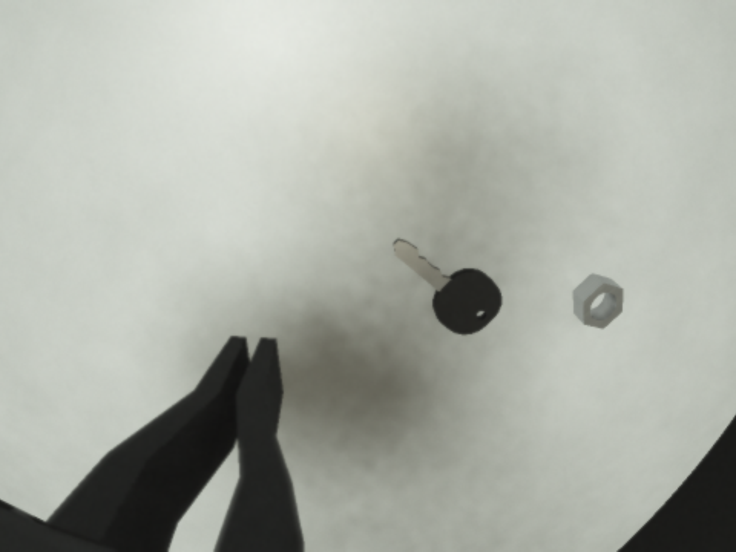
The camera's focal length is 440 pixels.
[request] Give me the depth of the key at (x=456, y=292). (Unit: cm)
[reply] 16 centimeters
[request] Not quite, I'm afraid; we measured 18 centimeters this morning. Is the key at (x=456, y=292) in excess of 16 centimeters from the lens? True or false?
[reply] true
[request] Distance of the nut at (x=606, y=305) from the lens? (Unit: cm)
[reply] 19 centimeters
